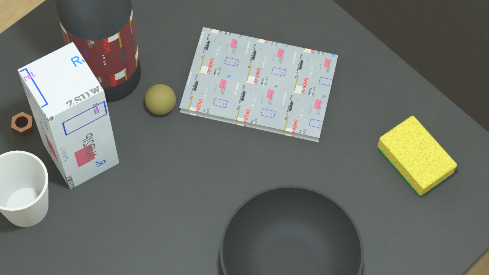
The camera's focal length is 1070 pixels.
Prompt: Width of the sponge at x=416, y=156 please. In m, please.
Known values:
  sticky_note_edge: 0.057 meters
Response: My estimate is 0.06 meters.

